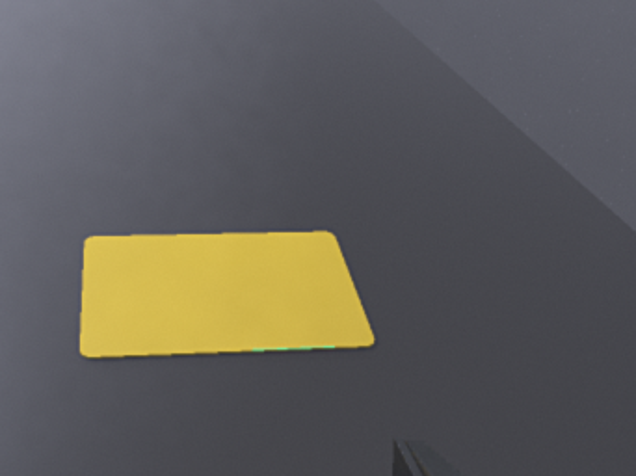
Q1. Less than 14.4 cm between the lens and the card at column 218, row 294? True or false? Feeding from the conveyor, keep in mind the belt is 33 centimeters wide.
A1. false

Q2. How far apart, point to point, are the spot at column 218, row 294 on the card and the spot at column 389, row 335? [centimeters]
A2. 5.3

